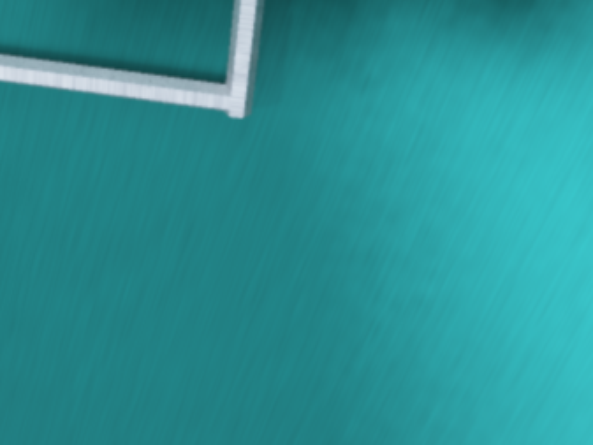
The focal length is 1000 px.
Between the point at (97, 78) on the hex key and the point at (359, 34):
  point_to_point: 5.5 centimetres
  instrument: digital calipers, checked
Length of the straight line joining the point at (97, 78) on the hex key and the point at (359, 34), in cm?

5.5

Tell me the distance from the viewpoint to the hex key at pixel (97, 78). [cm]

20.5

